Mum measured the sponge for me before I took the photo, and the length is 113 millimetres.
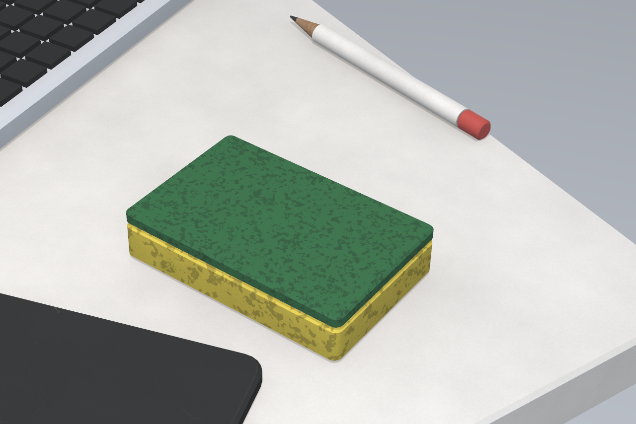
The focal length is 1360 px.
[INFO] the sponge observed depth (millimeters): 554
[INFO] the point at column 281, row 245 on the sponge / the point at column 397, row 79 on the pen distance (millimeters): 160
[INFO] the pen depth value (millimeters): 681
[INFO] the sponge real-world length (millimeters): 113
